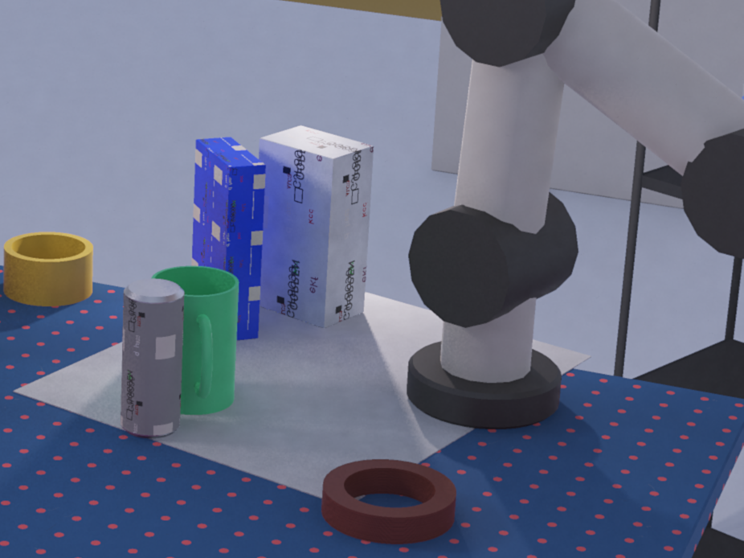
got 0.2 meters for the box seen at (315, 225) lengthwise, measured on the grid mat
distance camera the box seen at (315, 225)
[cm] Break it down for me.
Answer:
True size ≈ 20.0 cm (your figure)
Edges: (306, 321), (317, 130)
Size in the image = √((317 − 306)² + (321 − 130)²) = 191 px
Focal length ≈ 2270 px
Distance = focal length × true size / size in the image = 2270 × 20.0 / 191 = 237.7 cm
